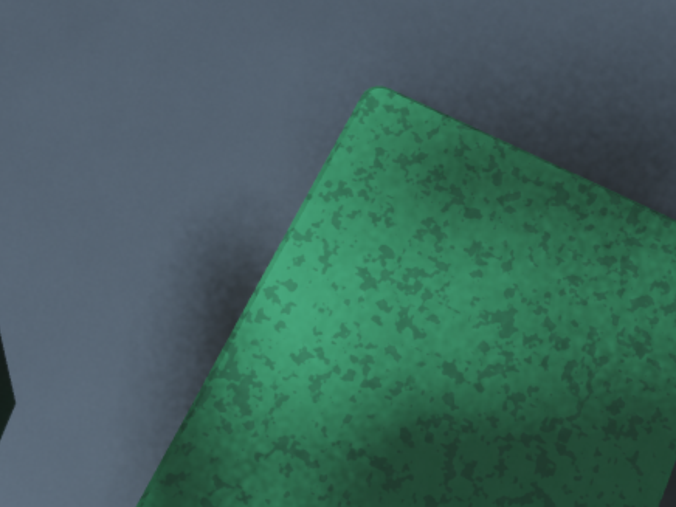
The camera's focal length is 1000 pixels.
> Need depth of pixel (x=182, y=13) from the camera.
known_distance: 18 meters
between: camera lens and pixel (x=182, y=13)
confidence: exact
18 meters can't be right. It looks like about 0.218 meters.
